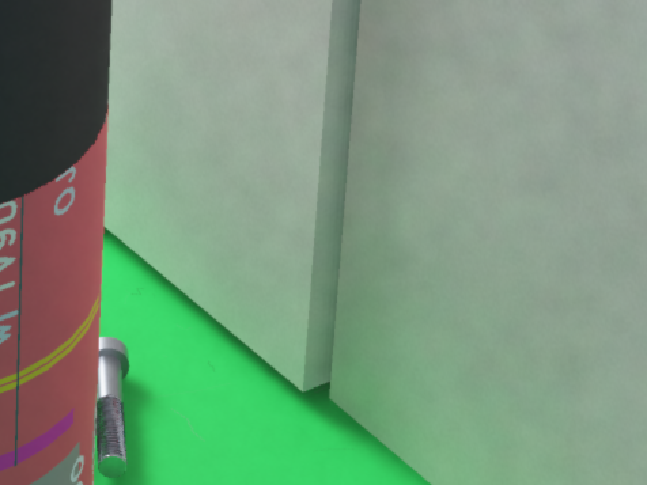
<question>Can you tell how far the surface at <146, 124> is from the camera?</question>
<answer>About 87.3 cm from the camera.</answer>
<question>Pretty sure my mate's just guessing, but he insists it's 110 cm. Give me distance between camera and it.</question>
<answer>Around 87.3 cm.</answer>
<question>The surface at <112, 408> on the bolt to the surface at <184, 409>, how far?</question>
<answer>Looks like 2 cm.</answer>
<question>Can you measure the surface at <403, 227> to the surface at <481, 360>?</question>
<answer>approx 3.1 cm</answer>
